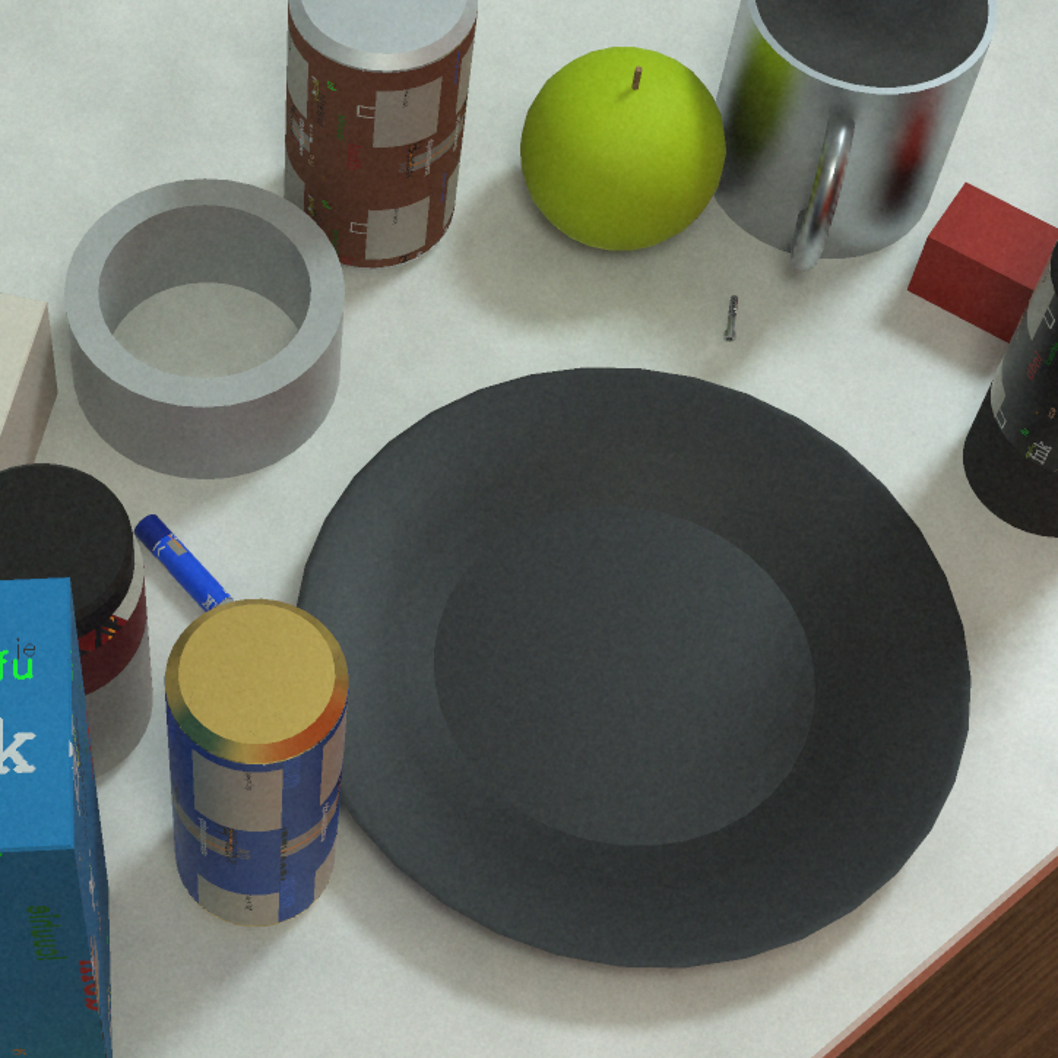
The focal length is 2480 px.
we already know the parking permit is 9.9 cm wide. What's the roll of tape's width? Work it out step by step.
Distance ≈ 87.8 cm
Edges: (67, 328), (341, 328)
Size in the image = 341 − 67 = 274 px
Actual size = distance × size in the image / focal length = 87.8 × 274 / 2480 = 9.7 cm
